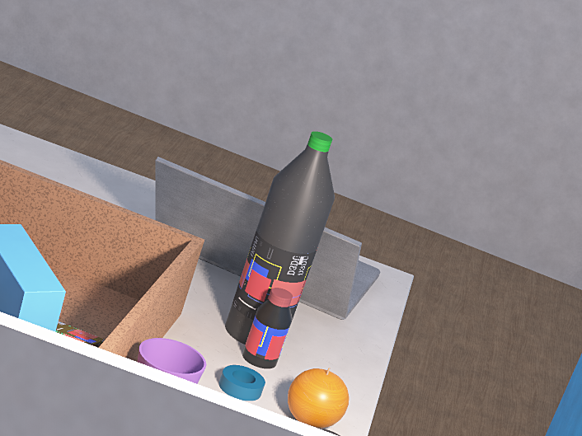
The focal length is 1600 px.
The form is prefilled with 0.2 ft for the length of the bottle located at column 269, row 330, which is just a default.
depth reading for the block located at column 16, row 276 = 6.1 ft
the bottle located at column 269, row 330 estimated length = 0.4 ft
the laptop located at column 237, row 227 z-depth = 7.6 ft
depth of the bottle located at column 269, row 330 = 7.1 ft
